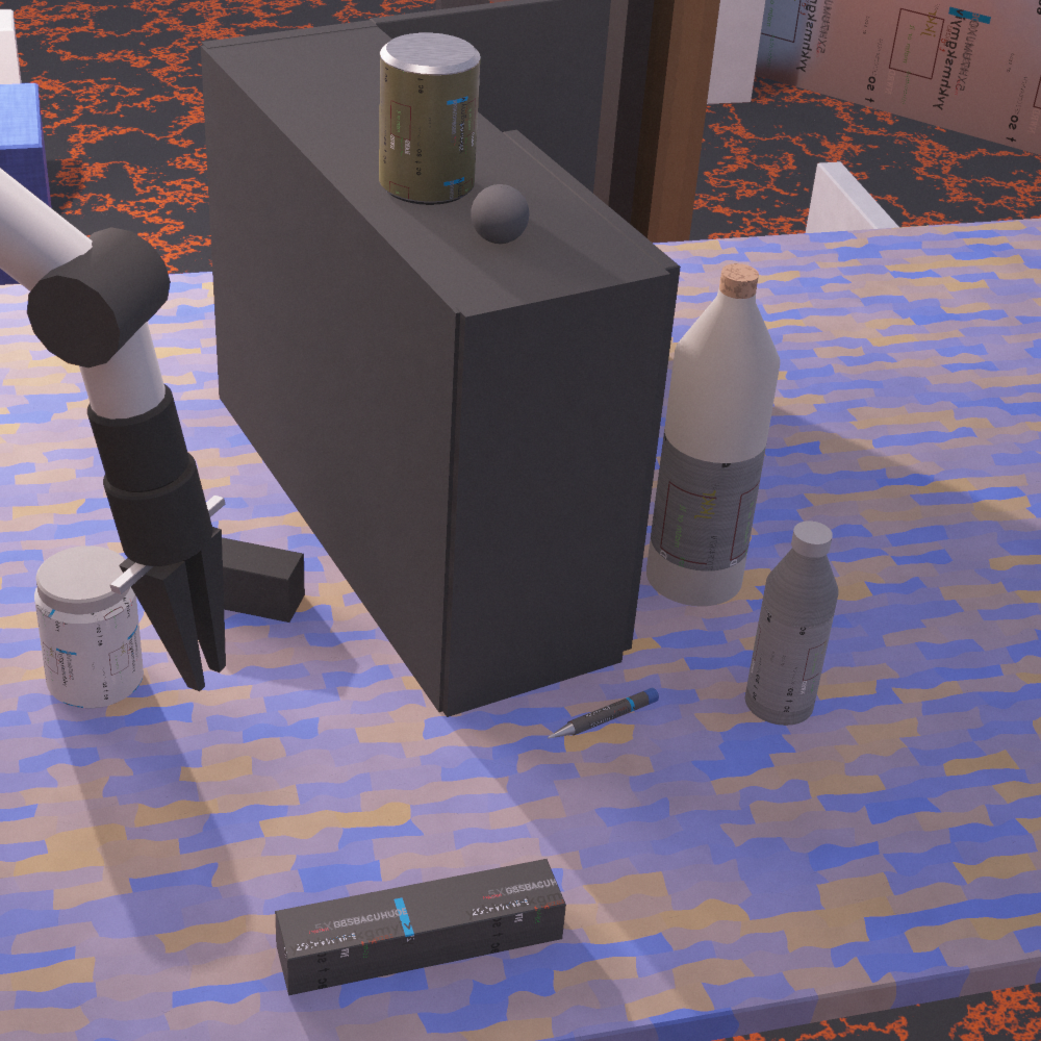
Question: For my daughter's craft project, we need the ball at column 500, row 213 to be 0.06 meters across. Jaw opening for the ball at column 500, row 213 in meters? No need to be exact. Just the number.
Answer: 0.04

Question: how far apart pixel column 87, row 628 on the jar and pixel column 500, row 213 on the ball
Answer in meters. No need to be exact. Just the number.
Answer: 0.45

